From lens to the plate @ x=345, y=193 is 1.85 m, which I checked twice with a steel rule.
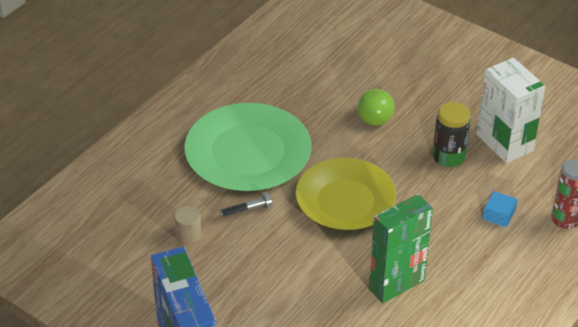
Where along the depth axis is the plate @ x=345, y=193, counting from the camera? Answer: 1.85 m.
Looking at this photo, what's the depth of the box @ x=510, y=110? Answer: Approximately 1.84 m.
